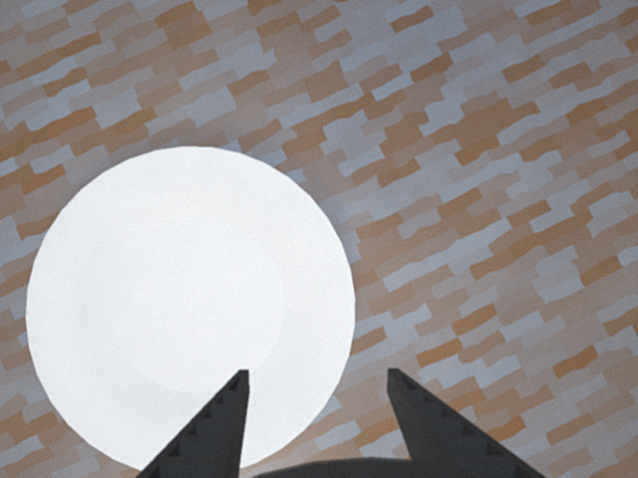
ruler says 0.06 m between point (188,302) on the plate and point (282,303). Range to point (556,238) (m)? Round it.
0.27 m from the camera.
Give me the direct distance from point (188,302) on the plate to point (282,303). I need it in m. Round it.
Straight line: 0.06 m.
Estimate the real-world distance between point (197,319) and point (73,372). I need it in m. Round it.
I get 0.08 m.
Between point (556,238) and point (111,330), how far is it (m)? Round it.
I get 0.3 m.
